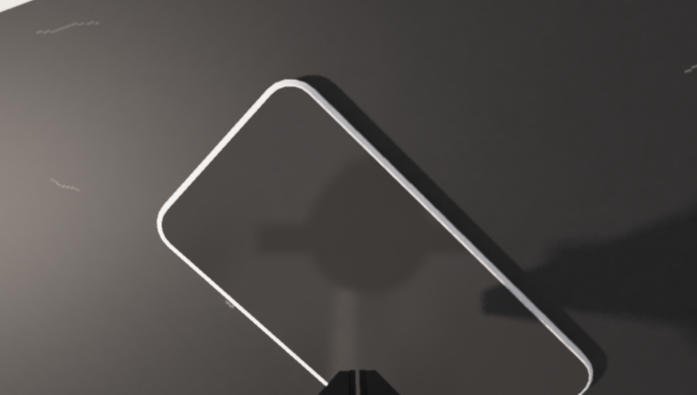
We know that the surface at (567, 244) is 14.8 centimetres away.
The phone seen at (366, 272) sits 14.5 centimetres from the camera.
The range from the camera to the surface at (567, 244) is 14.8 centimetres.
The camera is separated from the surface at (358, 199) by 14.1 centimetres.
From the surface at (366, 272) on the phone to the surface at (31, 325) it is 11.3 centimetres.
